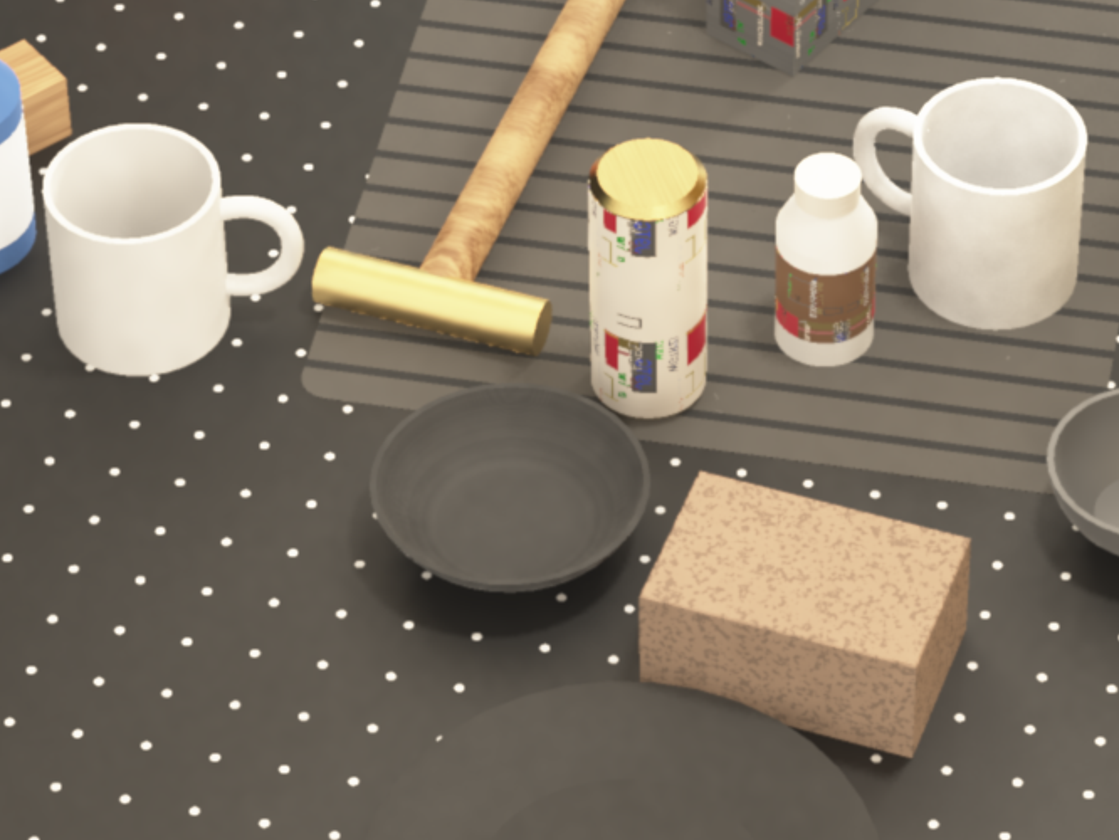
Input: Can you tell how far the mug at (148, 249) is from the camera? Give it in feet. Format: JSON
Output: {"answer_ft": 8}
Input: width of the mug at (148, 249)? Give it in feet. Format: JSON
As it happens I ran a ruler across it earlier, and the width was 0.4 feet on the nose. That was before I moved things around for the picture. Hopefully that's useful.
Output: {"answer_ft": 0.4}
